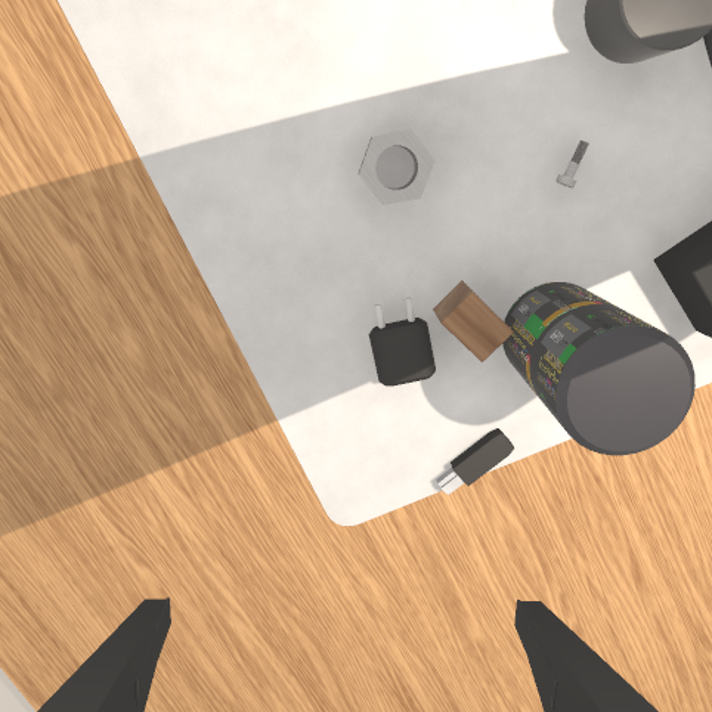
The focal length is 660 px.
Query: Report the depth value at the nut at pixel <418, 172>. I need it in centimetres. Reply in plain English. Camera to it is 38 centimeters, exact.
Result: The depth is 38 centimeters.
